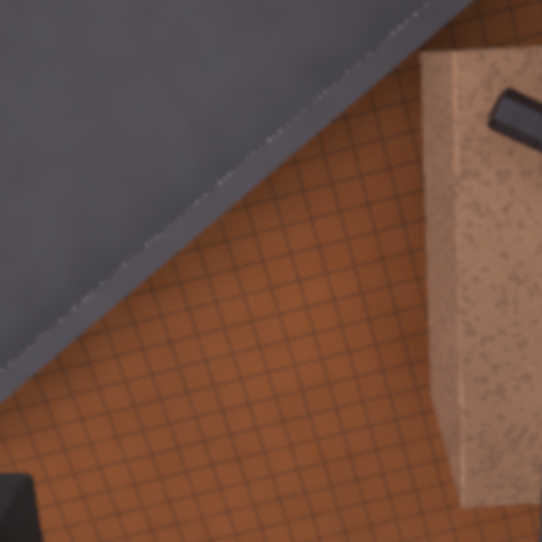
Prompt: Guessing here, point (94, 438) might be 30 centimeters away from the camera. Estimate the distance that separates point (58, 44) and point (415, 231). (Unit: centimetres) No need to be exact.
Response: 11

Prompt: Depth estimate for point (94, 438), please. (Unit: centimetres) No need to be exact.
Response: 25

